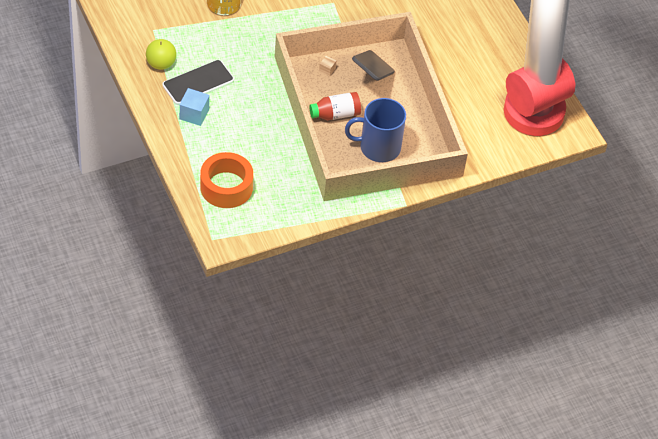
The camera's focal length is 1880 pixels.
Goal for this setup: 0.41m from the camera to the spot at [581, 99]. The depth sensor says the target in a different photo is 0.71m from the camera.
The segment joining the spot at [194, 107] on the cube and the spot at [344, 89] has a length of 0.33m.
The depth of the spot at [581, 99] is 4.89m.
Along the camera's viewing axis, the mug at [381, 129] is 3.8m out.
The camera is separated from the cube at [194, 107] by 3.88m.
